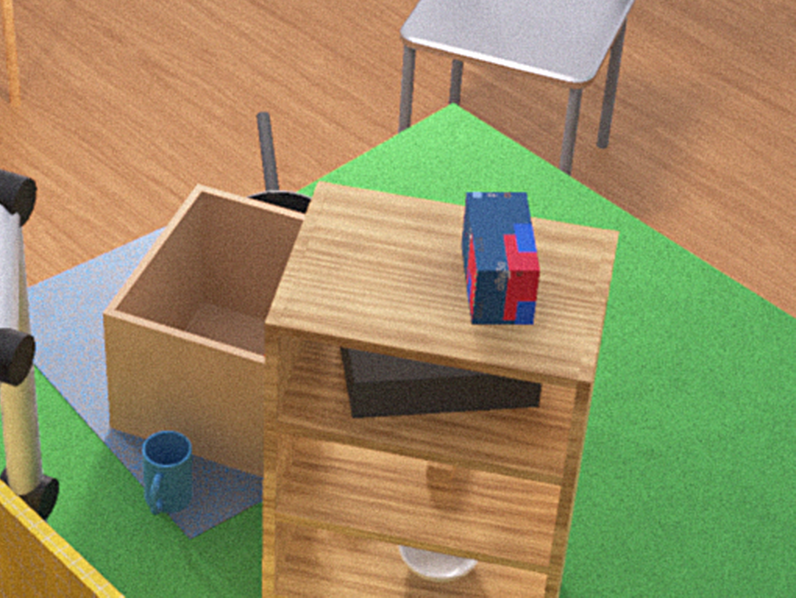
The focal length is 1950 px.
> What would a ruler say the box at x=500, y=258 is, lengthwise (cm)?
15 cm
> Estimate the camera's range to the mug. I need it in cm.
258 cm
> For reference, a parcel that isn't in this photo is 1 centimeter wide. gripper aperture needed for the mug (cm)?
6 cm
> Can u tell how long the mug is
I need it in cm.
11 cm
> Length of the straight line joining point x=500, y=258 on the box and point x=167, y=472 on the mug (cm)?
74 cm
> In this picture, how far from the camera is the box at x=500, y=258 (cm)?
202 cm
